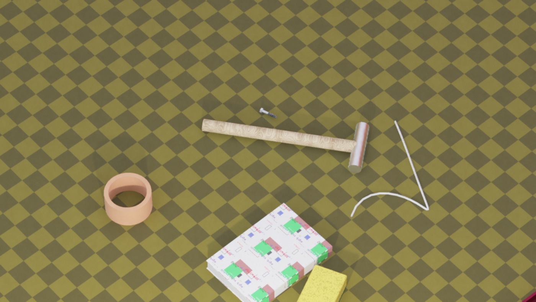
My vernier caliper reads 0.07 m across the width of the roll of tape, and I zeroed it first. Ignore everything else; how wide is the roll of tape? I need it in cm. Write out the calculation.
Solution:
Real span ≈ 7.0 cm (as stated)
Answer: 7.0 cm
